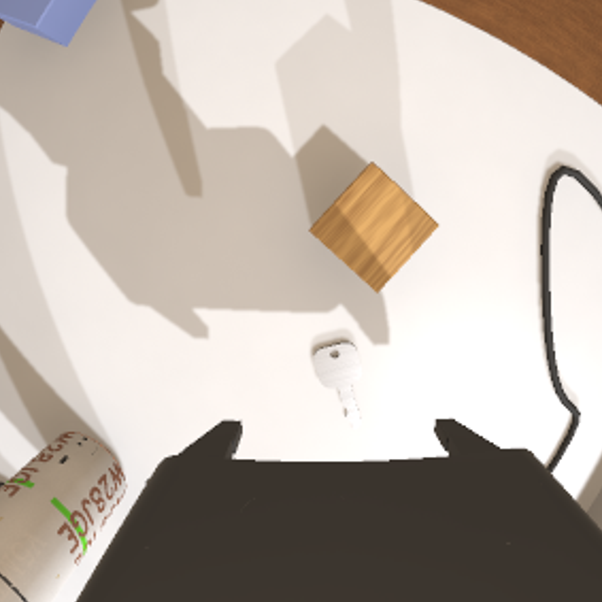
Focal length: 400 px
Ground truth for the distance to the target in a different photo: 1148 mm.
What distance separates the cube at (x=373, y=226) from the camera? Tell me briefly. The camera sees the cube at (x=373, y=226) at a depth of 134 mm.
